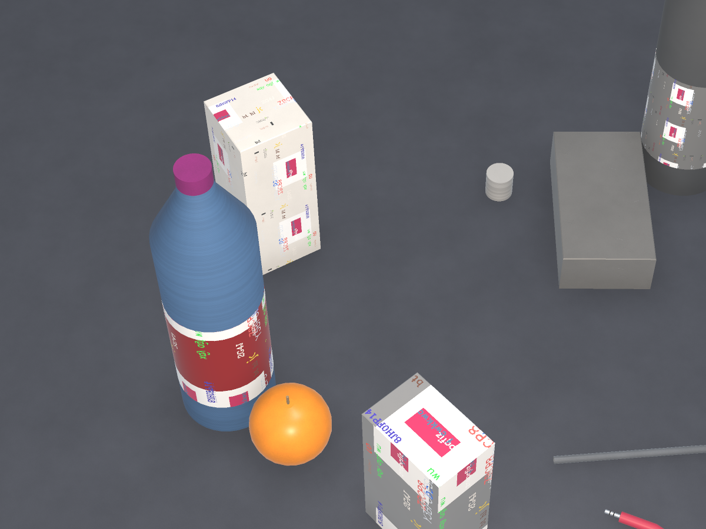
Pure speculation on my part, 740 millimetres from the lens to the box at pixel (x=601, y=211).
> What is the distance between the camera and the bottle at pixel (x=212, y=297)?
1201 millimetres
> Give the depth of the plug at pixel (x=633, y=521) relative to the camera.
1281 millimetres
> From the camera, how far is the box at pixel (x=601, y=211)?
1450 millimetres
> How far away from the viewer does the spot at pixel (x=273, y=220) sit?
1418 millimetres
